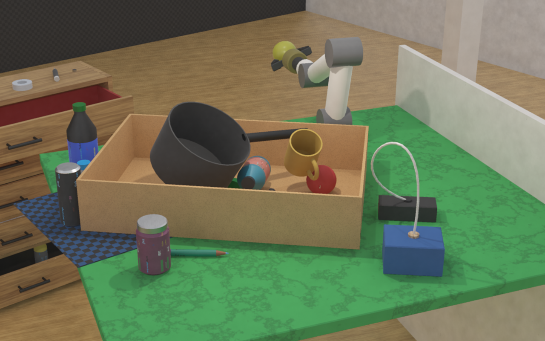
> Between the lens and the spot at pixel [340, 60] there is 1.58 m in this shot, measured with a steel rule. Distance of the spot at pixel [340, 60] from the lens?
Measured from the camera, the spot at pixel [340, 60] is 1.58 m away.
